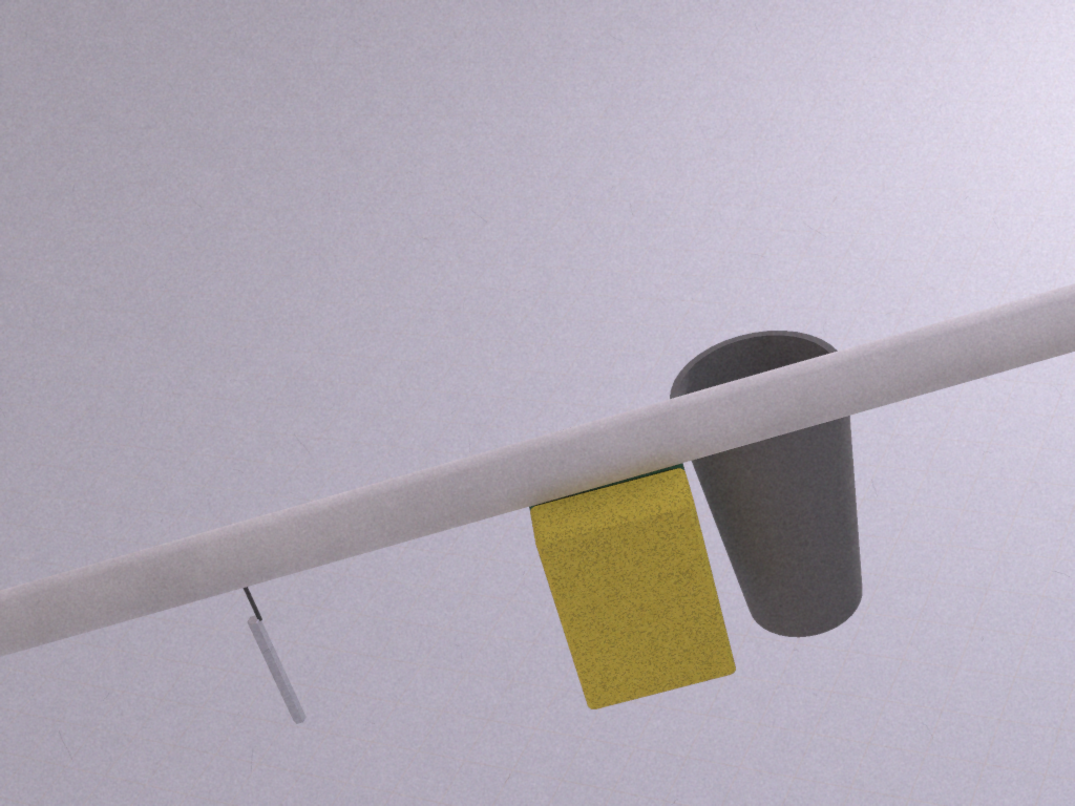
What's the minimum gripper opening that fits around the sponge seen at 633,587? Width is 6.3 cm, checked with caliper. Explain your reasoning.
Actual size = 6.3 cm (your figure)
There's nothing to calculate: the width is 6.3 cm.
